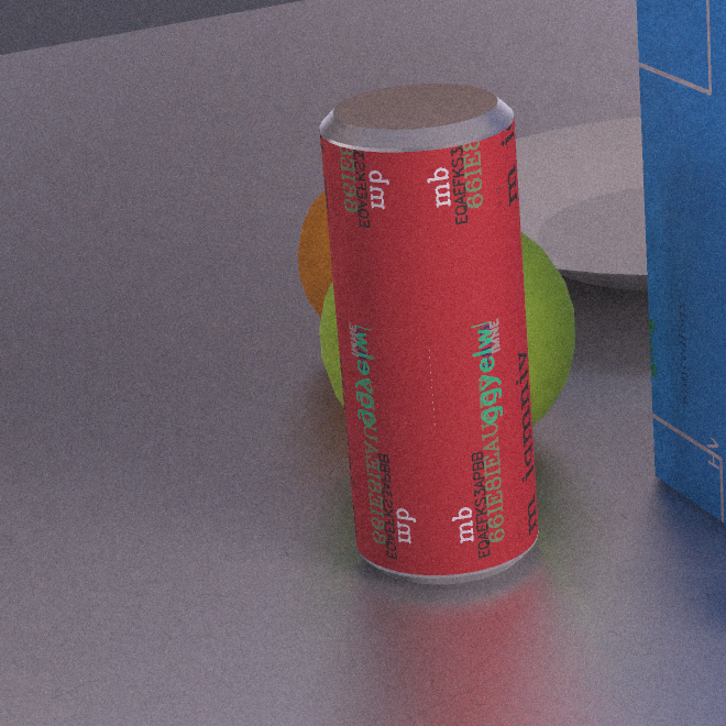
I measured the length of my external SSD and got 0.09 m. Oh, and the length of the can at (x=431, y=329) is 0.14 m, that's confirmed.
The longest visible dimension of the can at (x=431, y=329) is 0.14 m.
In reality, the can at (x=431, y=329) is 0.052 m wide.
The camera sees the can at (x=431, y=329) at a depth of 0.664 m.
